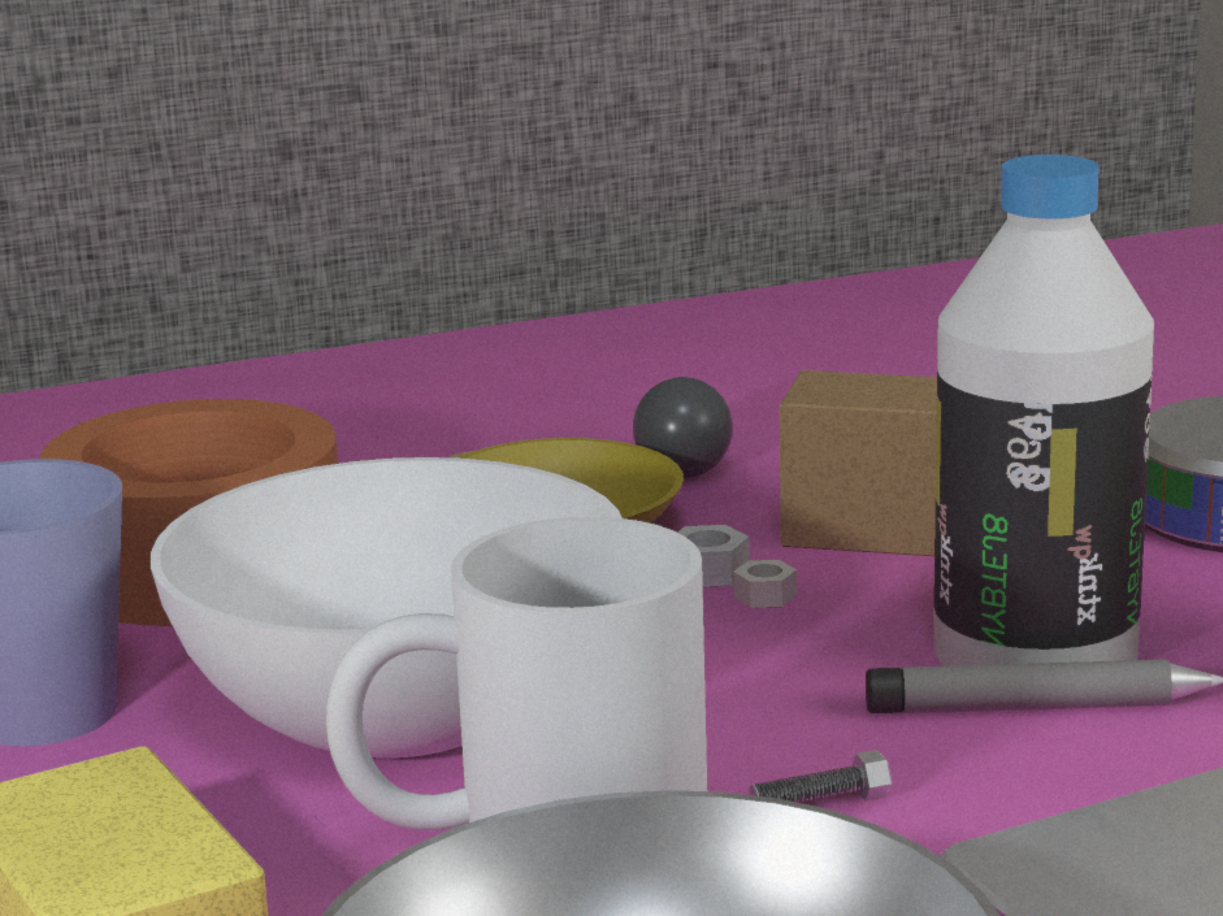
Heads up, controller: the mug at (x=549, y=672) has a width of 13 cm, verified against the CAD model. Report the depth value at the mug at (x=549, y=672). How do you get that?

True span ≈ 13.0 cm (from the question)
Endpoints: (329, 698), (704, 643)
Span in the image = sqrt((704 - 329)^2 + (698 - 643)^2) = 379 px
Focal length ≈ 2590 px
Depth = focal length * true span / span in the image = 2590 * 13.0 / 379 = 88.8 cm
